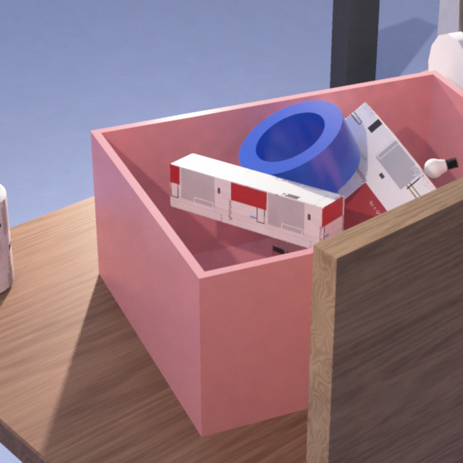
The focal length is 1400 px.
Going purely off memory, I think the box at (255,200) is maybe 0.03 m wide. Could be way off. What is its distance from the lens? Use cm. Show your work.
Physical span: about 5.7 cm
Edges: (247, 230), (263, 173)
Apparent span = sqrt((263 - 247)^2 + (230 - 173)^2) = 59 px
Distance from the camera = focal length * physical span / apparent span = 1400 * 5.7 / 59 = 135.3 cm
